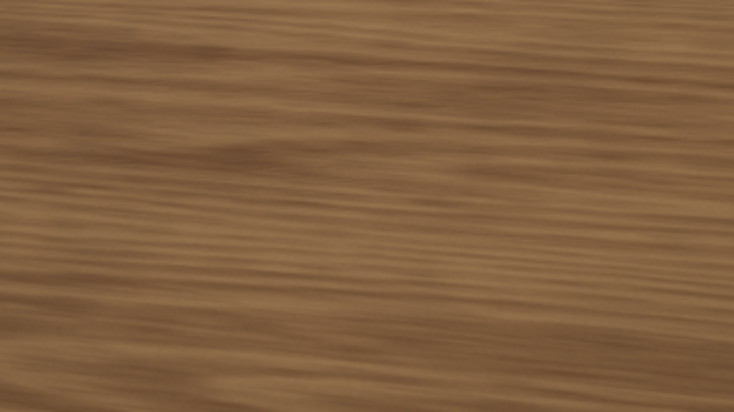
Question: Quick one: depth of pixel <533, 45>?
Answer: 0.183 m

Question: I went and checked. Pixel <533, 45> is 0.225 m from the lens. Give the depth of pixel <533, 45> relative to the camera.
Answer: 0.225 m

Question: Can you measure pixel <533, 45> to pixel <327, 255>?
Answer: 0.094 m

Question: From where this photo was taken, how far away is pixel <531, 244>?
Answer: 0.173 m

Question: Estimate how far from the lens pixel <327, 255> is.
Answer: 0.176 m

